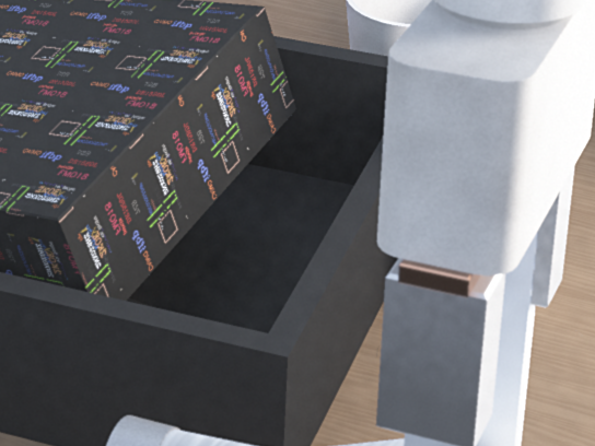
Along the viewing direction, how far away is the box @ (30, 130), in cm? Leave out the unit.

84.8

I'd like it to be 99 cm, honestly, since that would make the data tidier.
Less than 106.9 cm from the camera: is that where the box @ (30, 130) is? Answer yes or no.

Yes.

